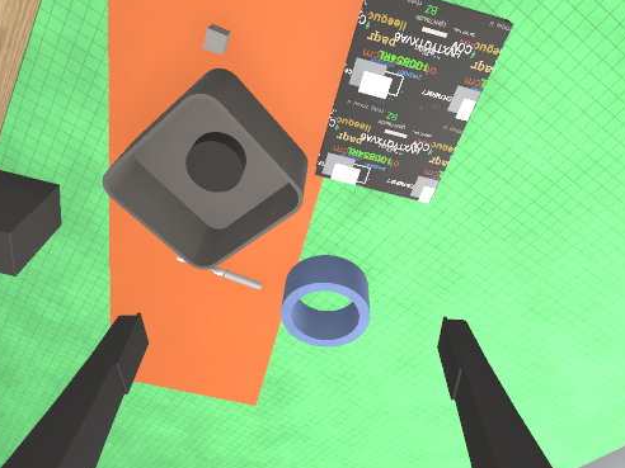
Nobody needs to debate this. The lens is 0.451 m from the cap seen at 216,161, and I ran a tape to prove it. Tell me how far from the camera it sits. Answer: That's given as 0.451 m.
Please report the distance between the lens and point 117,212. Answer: That's 0.522 m.
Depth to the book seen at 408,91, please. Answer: The depth is 0.409 m.
